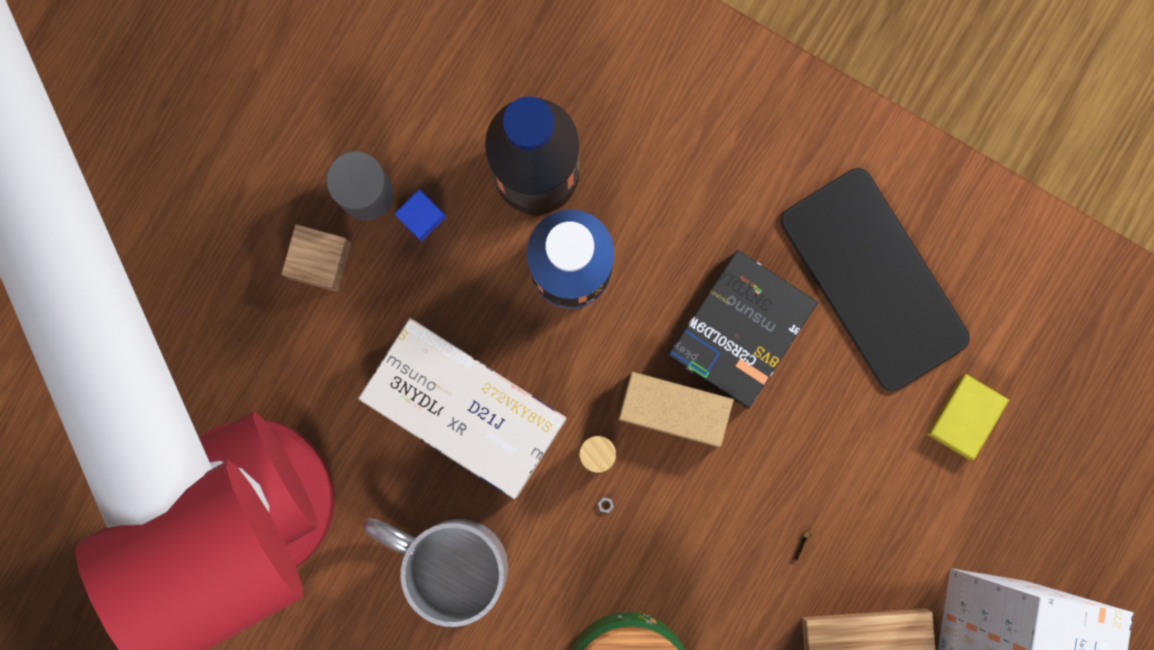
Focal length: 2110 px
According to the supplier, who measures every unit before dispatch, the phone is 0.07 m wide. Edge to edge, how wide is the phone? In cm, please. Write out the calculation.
Real size ≈ 7.0 cm, as given
Answer: 7.0 cm
